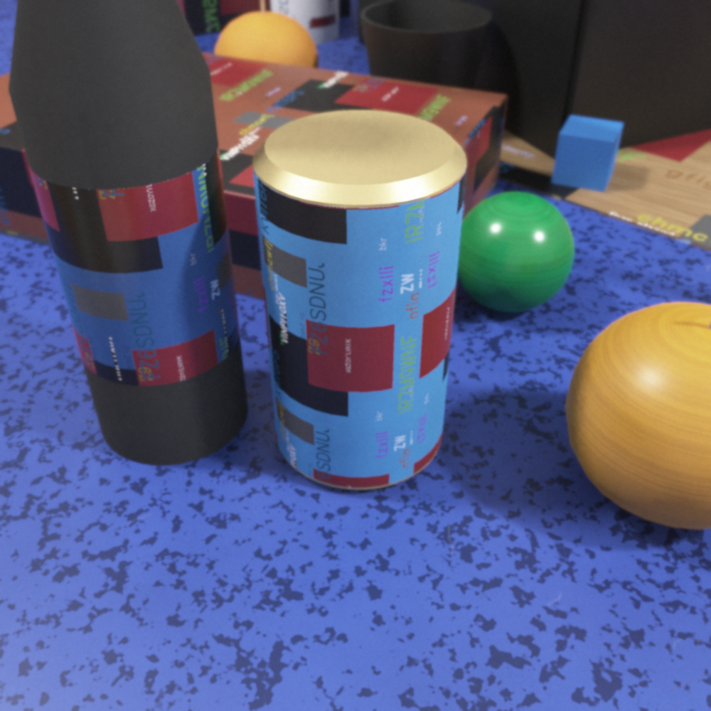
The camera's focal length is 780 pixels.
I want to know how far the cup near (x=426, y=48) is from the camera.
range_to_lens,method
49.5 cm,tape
49.5 cm
